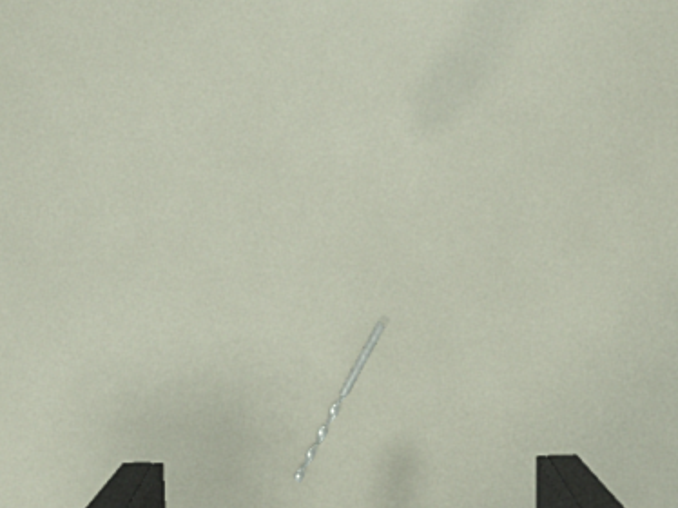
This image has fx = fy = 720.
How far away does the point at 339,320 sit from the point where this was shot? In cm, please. About 24.1 cm.
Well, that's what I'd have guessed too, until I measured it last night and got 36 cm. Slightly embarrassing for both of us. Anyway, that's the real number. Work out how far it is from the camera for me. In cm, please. The depth is 36 cm.
